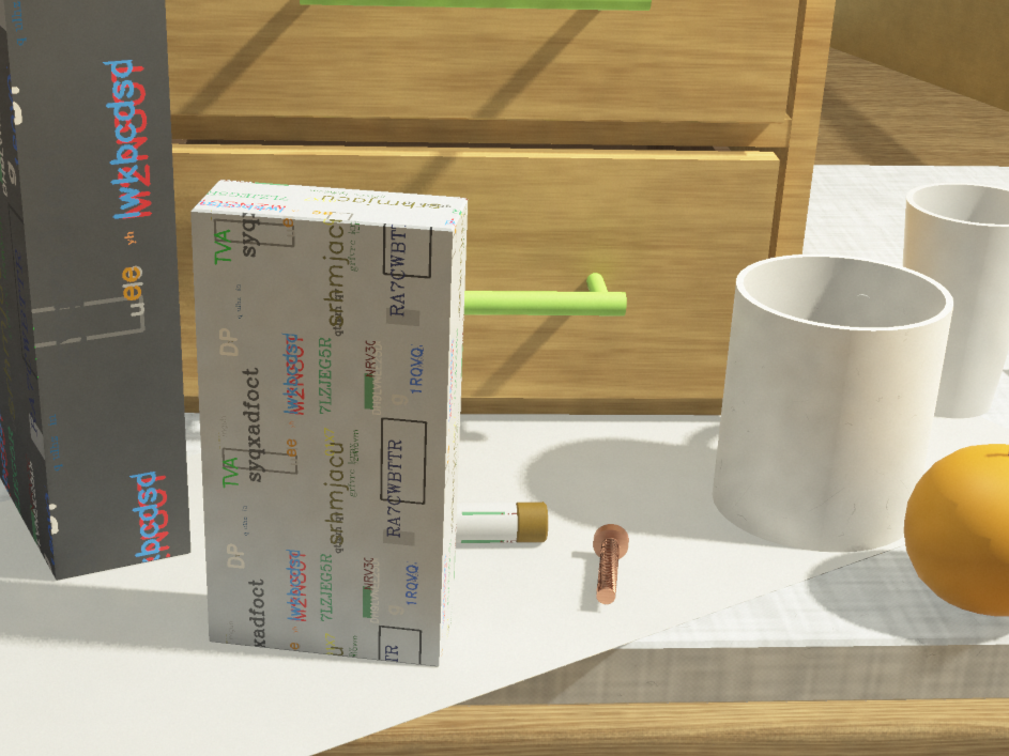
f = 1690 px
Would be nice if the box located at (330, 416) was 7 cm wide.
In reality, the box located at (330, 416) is 9 cm wide.
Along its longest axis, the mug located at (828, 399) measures 14 cm.
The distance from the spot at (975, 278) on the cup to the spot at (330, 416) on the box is 38 cm.
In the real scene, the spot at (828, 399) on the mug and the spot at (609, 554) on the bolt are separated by 11 cm, point to point.
